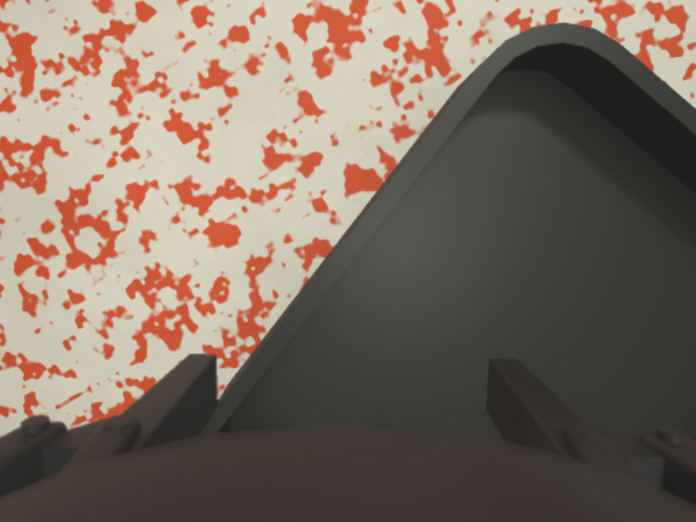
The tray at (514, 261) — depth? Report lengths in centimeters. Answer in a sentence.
I'd say 23.9 cm.
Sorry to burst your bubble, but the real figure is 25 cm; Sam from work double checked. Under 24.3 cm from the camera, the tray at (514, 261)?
No.
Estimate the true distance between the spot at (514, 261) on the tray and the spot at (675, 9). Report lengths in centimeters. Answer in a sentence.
It comes to 13.7 cm.
